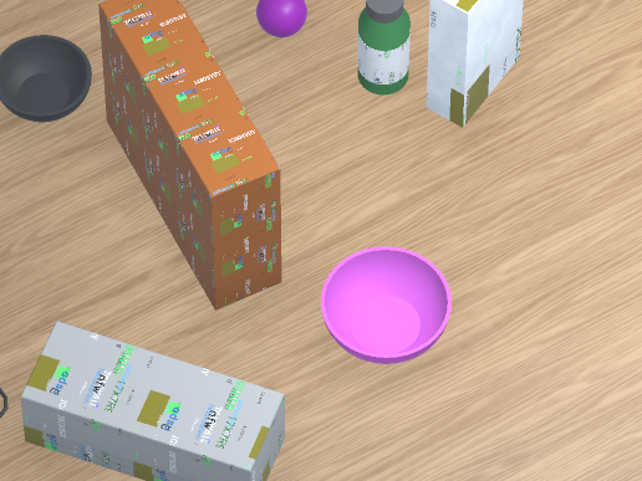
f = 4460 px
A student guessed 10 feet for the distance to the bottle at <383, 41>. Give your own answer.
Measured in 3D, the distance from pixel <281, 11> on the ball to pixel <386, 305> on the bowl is 1 foot.
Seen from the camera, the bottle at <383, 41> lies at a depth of 12 feet.
